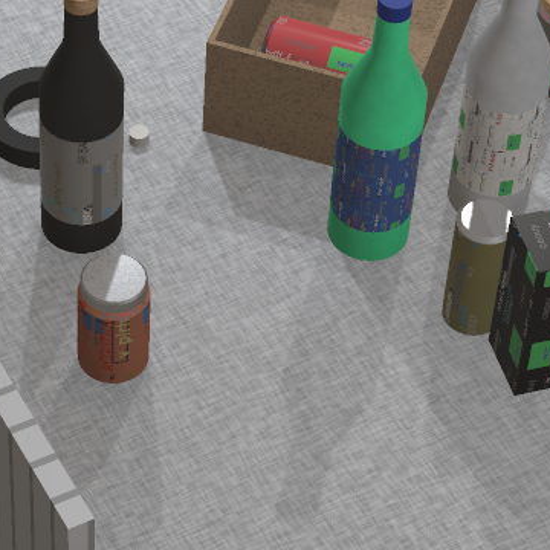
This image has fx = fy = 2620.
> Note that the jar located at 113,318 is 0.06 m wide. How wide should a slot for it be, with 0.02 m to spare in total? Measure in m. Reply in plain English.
Going by the figure you gave, it's 0.08 m.
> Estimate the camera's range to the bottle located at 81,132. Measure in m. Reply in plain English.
The depth of the bottle located at 81,132 is 2.27 m.
